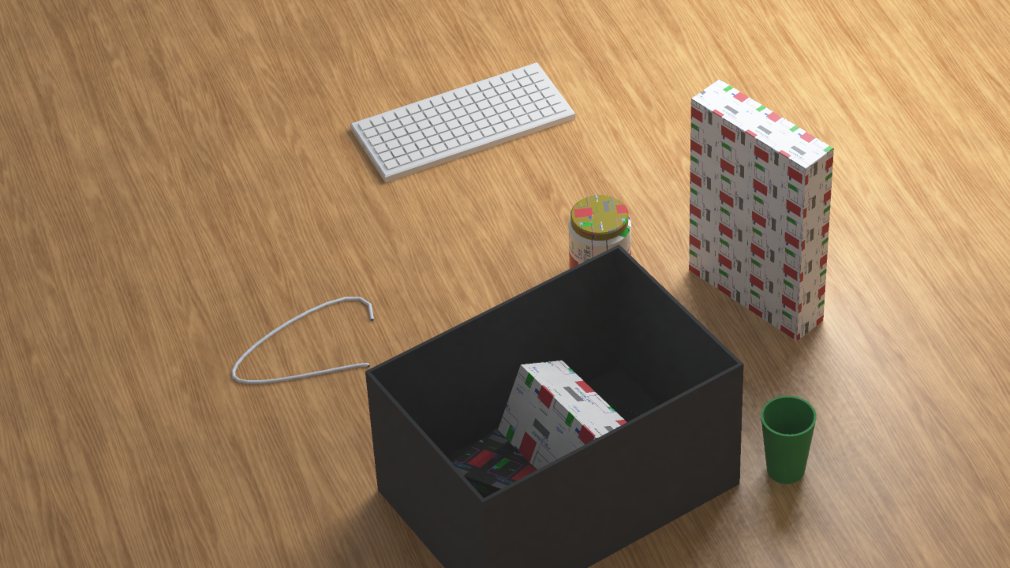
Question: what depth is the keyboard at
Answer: 13.1 feet

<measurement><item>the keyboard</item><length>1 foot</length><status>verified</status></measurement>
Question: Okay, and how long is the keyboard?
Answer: 1 foot

